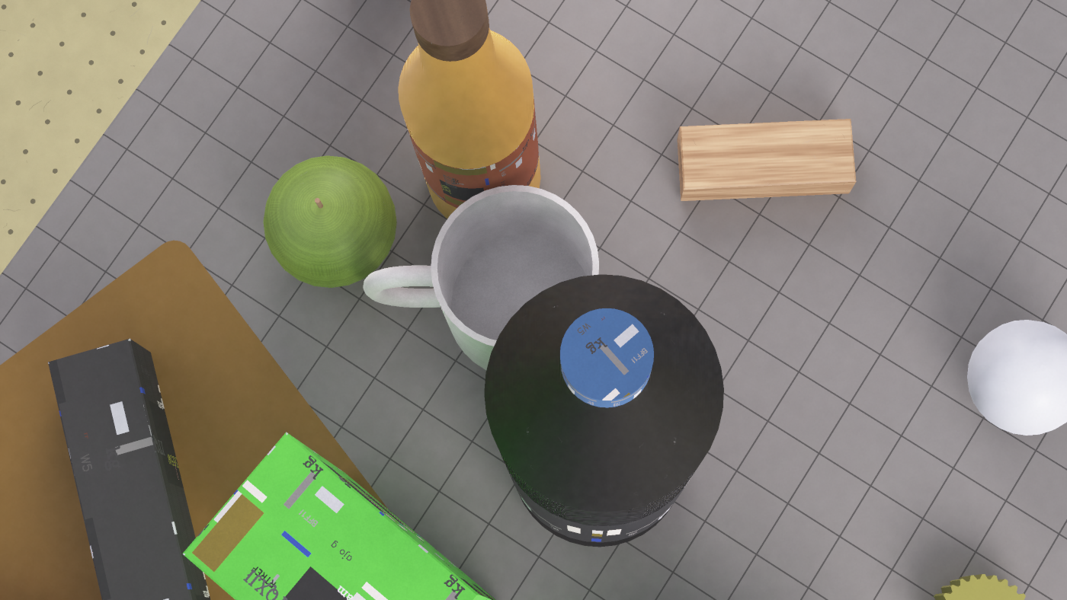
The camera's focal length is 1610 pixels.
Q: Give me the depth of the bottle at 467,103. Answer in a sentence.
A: The bottle at 467,103 sits 67.9 centimeters from the camera.
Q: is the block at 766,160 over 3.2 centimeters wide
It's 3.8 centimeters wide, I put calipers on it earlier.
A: yes
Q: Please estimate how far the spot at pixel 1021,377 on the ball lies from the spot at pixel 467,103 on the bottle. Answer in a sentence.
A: Measured point to point, the spot at pixel 1021,377 on the ball and the spot at pixel 467,103 on the bottle are 29.6 centimeters apart.
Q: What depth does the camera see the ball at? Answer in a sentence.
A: The range from the camera to the ball is 75.7 centimeters.
